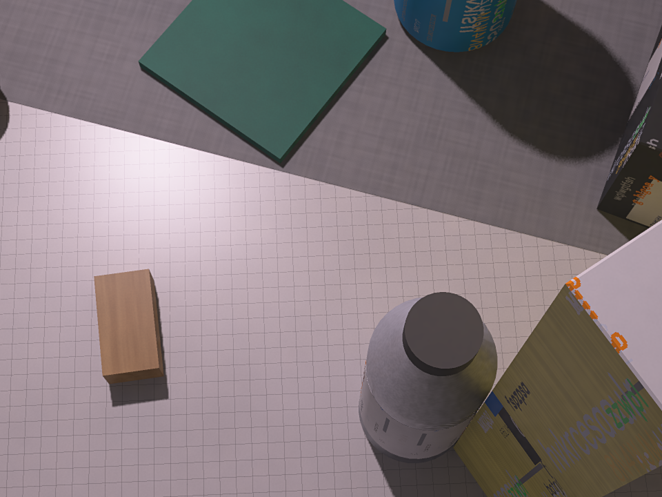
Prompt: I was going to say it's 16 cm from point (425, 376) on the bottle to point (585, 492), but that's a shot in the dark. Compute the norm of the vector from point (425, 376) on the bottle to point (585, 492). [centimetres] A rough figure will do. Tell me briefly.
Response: About 8 cm.

